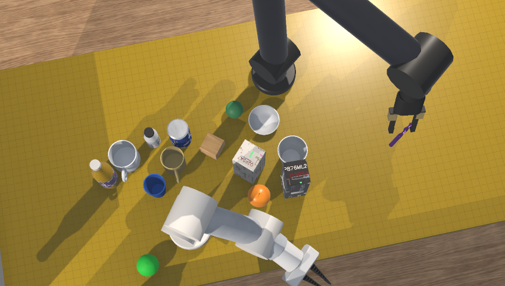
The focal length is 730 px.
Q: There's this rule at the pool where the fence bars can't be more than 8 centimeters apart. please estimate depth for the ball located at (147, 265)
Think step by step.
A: Actual size: about 6.4 cm
Edge pixels: (140, 257), (155, 272)
Apparent size = sqrt((155 - 140)^2 + (272 - 257)^2) = 21 px
Distance = focal length * actual size / apparent size = 730 * 6.4 / 21 = 222.5 cm
